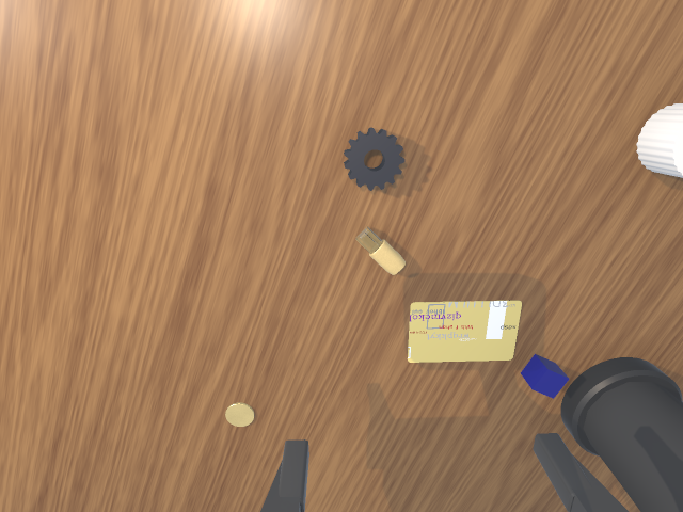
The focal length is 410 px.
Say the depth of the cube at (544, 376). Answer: 312 mm
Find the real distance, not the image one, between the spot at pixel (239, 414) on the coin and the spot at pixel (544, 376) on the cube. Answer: 246 mm
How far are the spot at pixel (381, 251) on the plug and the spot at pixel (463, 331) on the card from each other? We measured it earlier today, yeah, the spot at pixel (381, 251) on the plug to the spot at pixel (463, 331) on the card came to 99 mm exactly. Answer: 99 mm
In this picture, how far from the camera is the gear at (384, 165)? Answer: 259 mm
